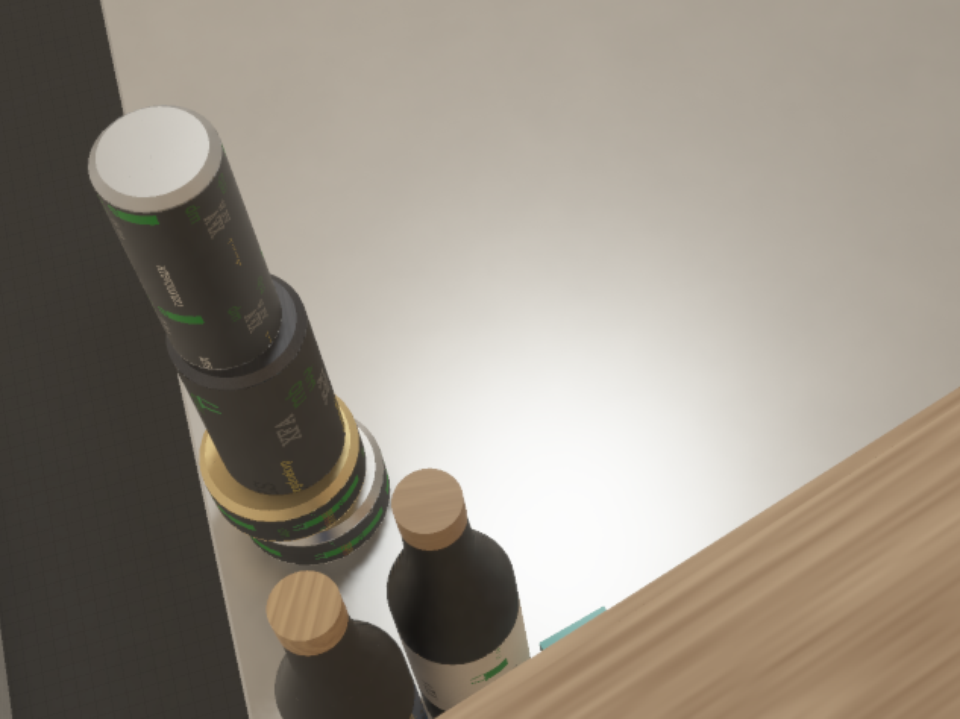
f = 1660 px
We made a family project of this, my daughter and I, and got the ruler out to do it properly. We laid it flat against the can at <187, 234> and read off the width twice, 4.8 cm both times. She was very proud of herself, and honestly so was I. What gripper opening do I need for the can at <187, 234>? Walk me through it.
Actual size = 4.8 cm (your figure)
There's nothing to calculate: the width is 4.8 cm.
